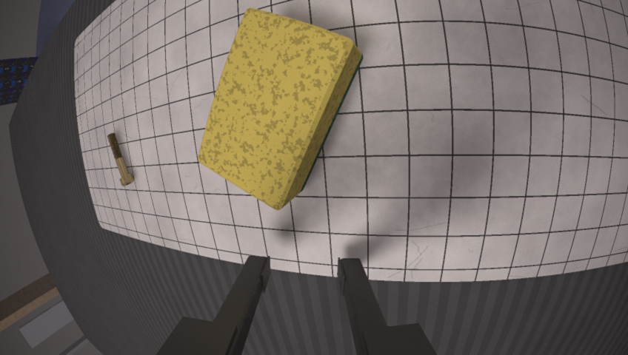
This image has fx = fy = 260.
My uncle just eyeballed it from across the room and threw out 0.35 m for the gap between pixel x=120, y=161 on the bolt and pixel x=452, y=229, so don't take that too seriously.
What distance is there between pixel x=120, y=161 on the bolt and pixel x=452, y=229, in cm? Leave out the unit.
29.6
